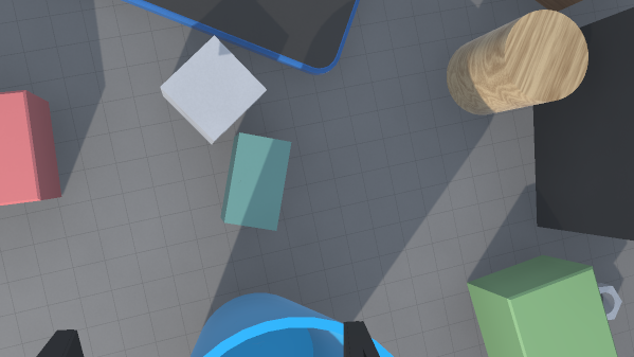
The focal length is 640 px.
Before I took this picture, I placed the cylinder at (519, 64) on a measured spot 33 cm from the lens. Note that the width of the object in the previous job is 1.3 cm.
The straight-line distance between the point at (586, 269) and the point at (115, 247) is 27 cm.
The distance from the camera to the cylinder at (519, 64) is 33 cm.
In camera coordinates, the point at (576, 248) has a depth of 42 cm.
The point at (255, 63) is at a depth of 38 cm.
